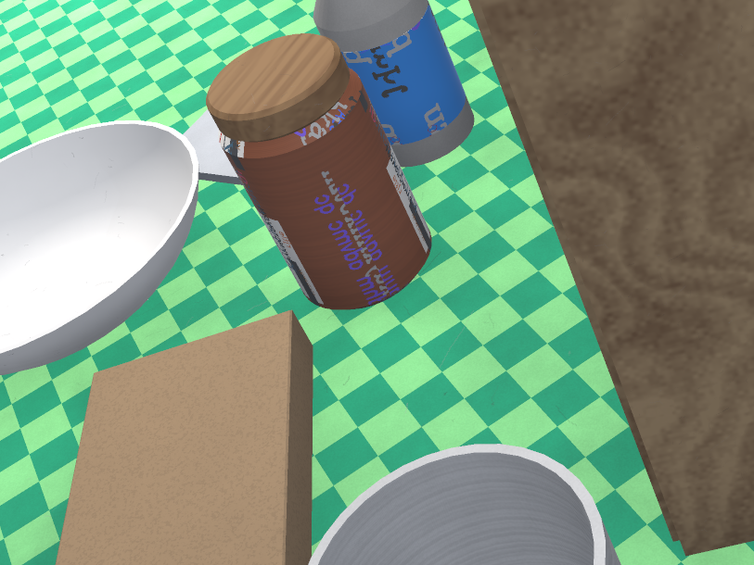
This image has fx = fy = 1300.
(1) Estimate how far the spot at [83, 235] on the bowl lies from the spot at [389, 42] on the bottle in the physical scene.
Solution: about 0.215 metres
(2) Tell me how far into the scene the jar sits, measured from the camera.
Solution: about 0.548 metres
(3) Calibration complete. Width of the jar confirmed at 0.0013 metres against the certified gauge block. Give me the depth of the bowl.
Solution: about 0.71 metres
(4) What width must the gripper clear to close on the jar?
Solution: It looks closer to 0.064 metres, so I'd double-check that 0.0013 metres.
